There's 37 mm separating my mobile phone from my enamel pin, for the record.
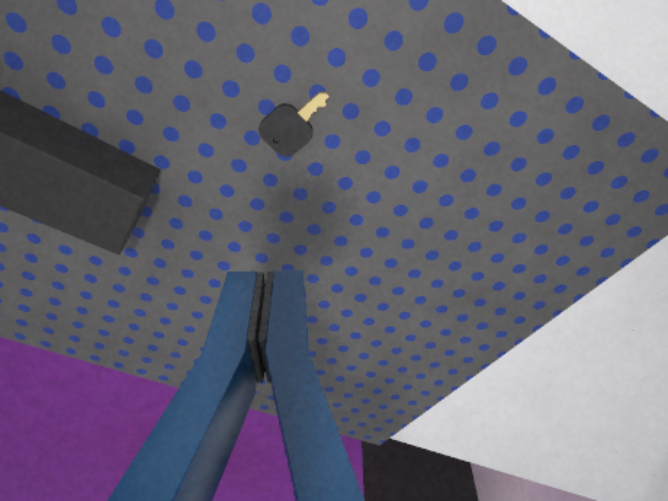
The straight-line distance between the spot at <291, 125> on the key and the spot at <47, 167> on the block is 138 mm.
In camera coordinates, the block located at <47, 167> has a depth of 249 mm.
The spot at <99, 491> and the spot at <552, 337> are 2552 mm apart.
